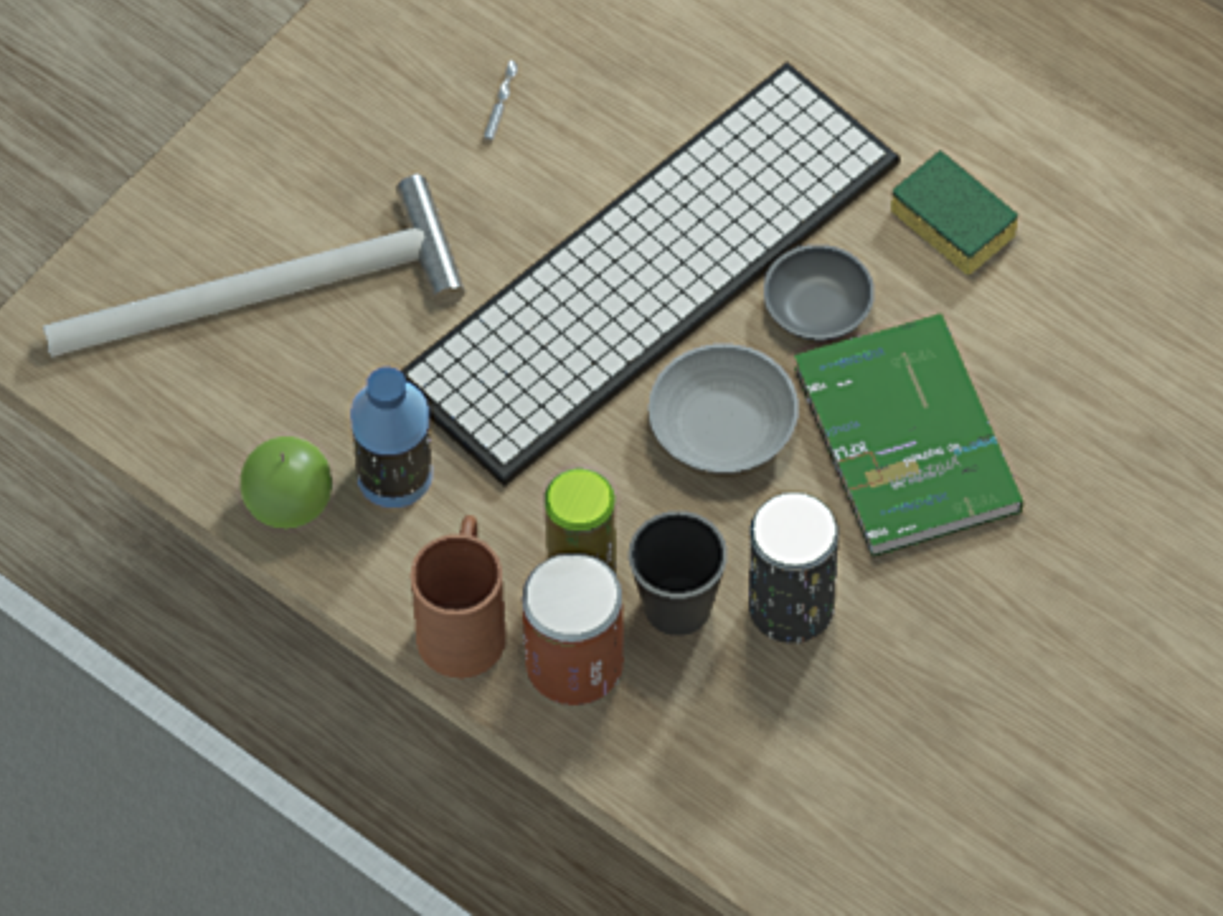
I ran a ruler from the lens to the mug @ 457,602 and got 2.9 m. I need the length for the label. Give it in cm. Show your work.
Distance = 290.0 cm (your figure)
Edge pixels: (452, 537), (465, 676)
Size in the image = √((465 − 452)² + (676 − 537)²) = 140 px
Focal length ≈ 5120 px
True size = distance × size in the image ÷ focal length = 290.0 × 140 ÷ 5120 = 7.9 cm
